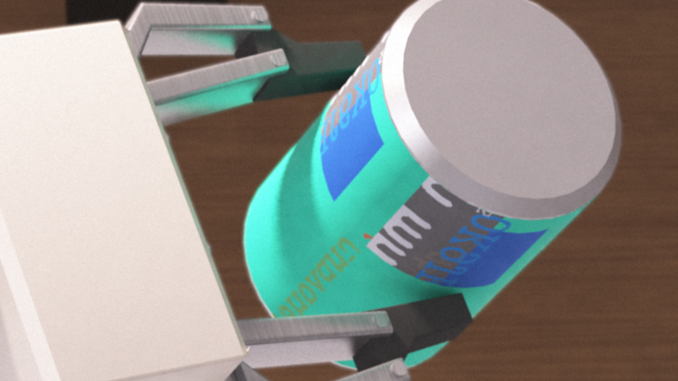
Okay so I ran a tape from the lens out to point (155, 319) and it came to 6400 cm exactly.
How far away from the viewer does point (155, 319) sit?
Roughly 79 cm. The 6400 cm figure must have the wrong number or unit.
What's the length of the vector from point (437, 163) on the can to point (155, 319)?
9 cm.
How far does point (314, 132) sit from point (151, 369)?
12 cm.
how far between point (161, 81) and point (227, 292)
151 cm.
